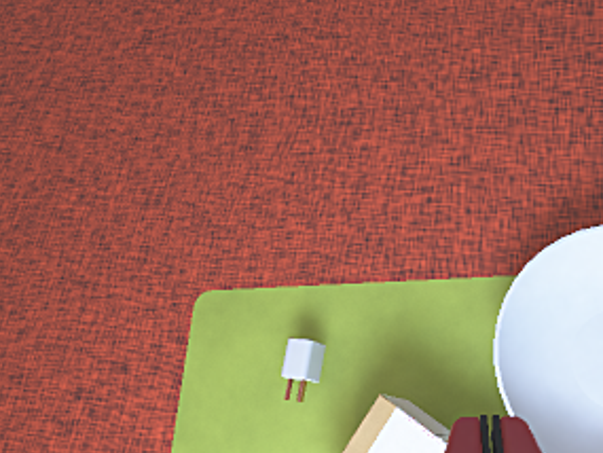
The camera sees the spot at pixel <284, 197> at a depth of 0.614 meters.
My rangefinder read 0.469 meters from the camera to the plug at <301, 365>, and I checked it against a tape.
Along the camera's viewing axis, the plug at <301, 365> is 0.469 meters out.
